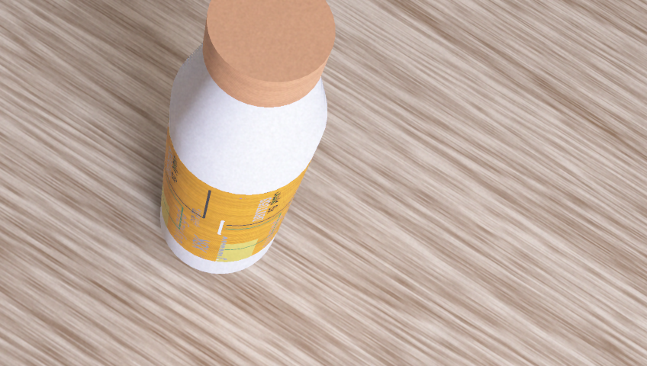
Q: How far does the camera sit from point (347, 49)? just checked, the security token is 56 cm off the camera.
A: About 36.8 cm from the camera.
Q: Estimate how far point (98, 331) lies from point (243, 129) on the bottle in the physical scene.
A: Estimated: 12 cm.
